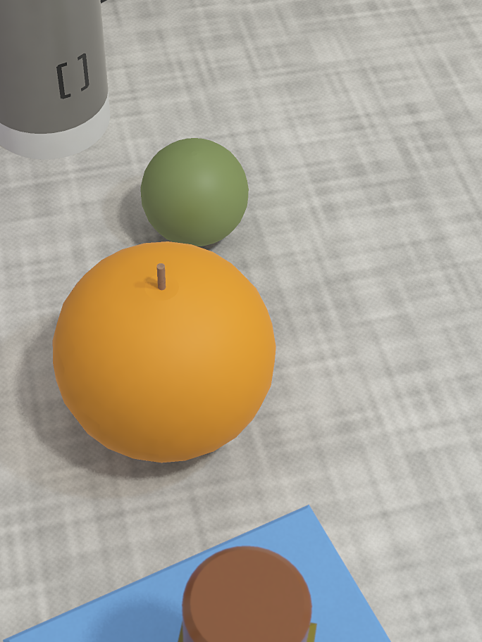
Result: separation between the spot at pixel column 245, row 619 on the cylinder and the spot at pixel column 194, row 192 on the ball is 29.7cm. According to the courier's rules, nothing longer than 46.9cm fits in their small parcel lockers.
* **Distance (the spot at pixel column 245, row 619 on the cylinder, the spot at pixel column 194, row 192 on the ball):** 29.7cm
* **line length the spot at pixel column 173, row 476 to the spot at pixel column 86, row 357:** 7.2cm
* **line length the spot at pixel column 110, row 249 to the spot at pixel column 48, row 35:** 9.8cm
